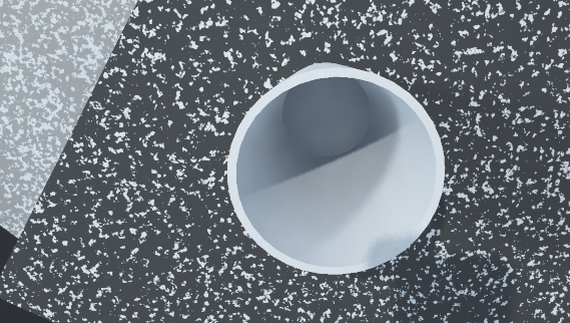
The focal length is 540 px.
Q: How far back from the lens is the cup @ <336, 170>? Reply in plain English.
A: It's roughly 0.276 m from the lens.
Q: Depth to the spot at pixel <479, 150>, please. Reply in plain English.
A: I'd estimate 0.294 m.
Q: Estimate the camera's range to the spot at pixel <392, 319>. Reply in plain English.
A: Looks like 0.328 m.
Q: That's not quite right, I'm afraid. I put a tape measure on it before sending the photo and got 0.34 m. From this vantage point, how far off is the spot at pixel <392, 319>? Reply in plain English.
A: The depth is 0.34 m.
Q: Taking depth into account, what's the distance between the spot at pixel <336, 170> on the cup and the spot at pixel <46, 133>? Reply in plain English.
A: It comes to 0.162 m.
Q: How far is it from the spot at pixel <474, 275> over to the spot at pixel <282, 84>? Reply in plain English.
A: It comes to 0.212 m.
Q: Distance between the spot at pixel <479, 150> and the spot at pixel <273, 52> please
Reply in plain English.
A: It comes to 0.131 m.
